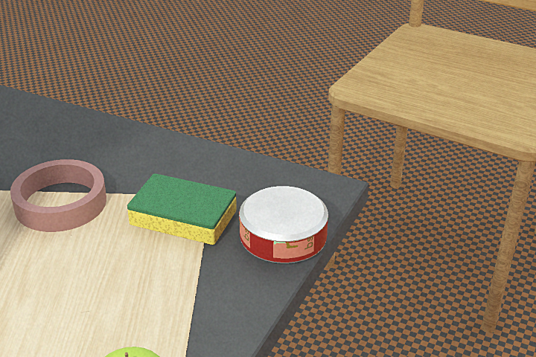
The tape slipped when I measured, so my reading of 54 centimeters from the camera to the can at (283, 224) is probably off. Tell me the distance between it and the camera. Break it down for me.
Physical size ≈ 8.2 cm
Edge pixels: (240, 224), (327, 224)
Apparent size = 327 - 240 = 87 px
Focal length ≈ 770 px
Depth = focal length * physical size / apparent size = 770 * 8.2 / 87 = 72.6 cm
